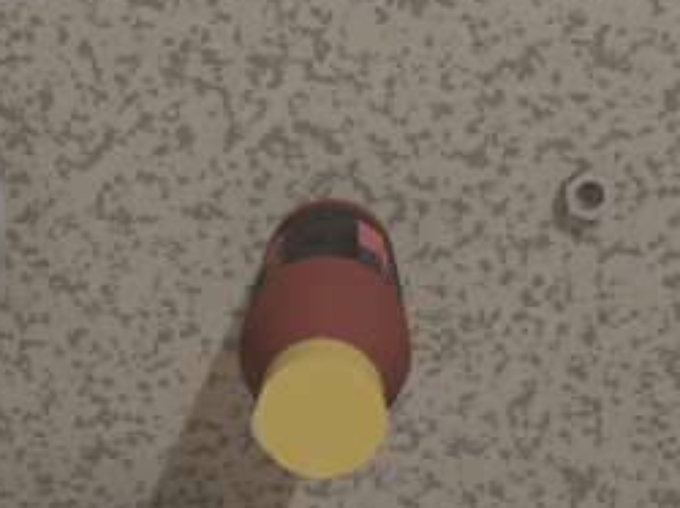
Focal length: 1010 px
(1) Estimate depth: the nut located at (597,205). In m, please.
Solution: The depth is 0.367 m.
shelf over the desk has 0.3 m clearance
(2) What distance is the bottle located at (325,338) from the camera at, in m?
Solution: Around 0.246 m.
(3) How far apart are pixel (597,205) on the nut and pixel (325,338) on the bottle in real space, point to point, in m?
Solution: Straight line: 0.159 m.
